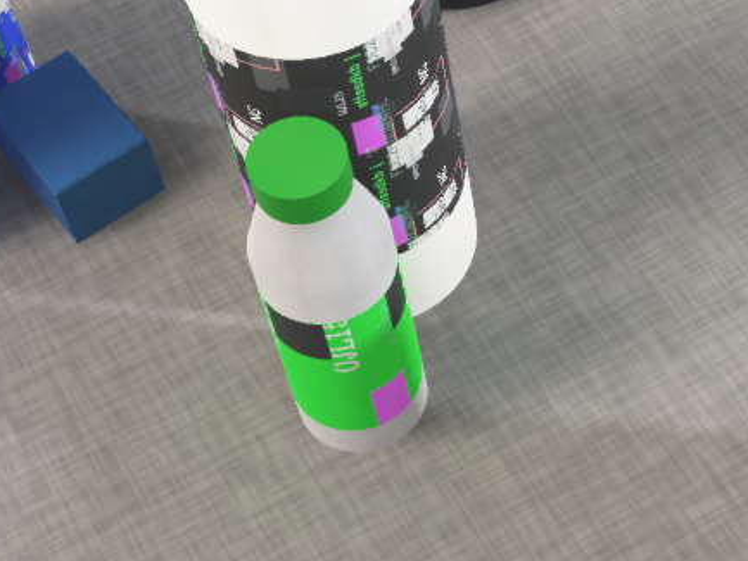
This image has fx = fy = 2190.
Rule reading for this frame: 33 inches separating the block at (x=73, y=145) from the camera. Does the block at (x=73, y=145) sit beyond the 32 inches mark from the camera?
yes
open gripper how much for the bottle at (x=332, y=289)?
2 inches
